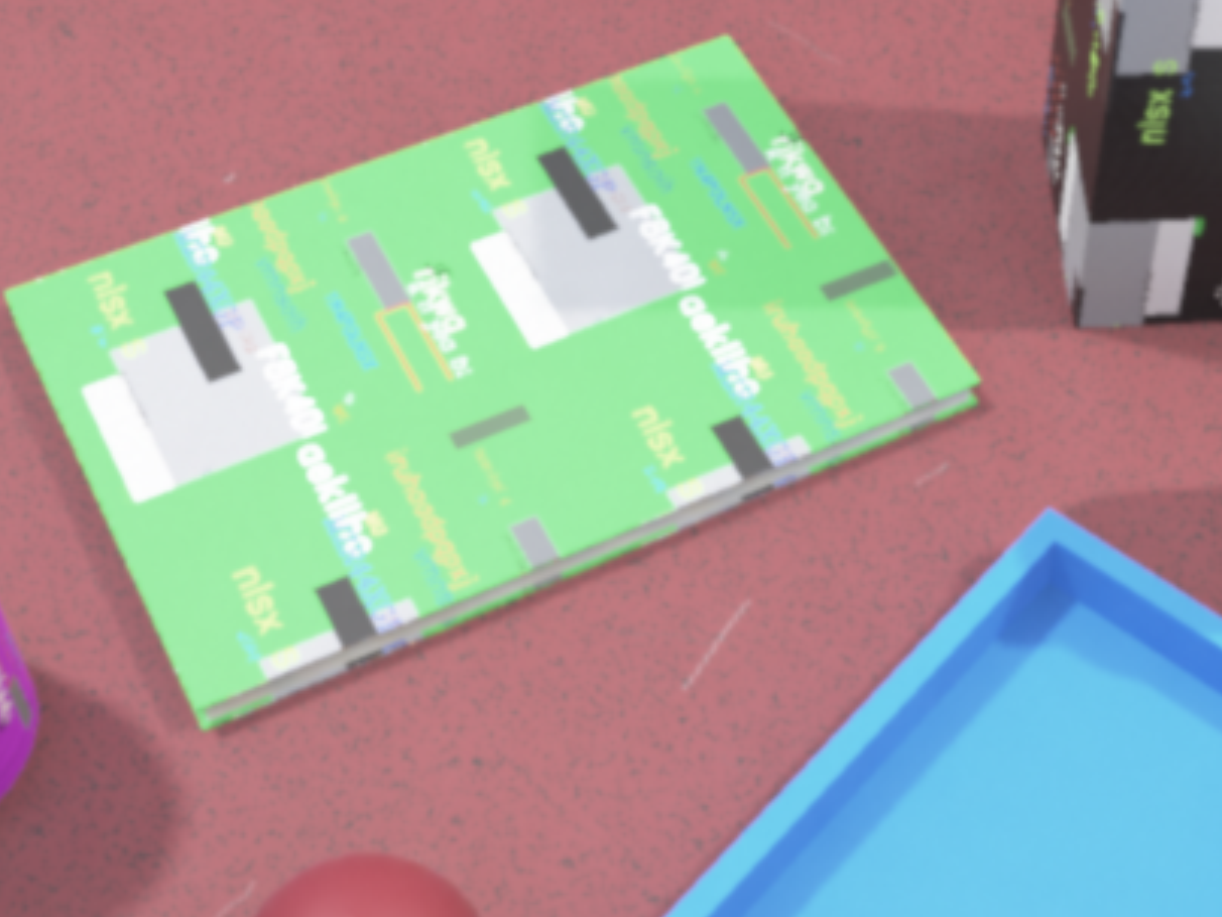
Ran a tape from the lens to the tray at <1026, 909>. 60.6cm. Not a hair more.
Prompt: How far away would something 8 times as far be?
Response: 484.8cm.

